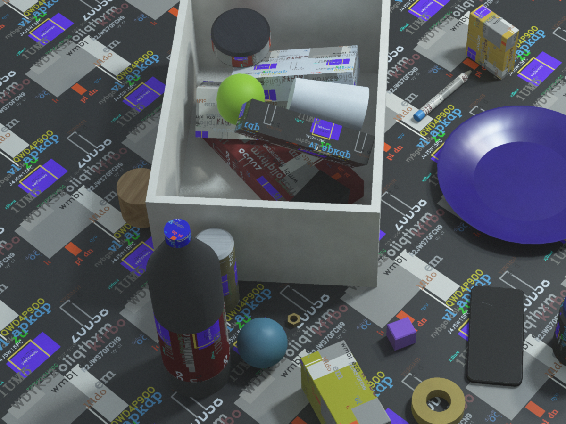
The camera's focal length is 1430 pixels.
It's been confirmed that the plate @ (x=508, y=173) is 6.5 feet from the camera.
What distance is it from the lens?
6.5 feet.
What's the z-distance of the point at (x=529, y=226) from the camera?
6.3 feet.
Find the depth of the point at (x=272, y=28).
6.7 feet.
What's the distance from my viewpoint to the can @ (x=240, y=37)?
6.4 feet.
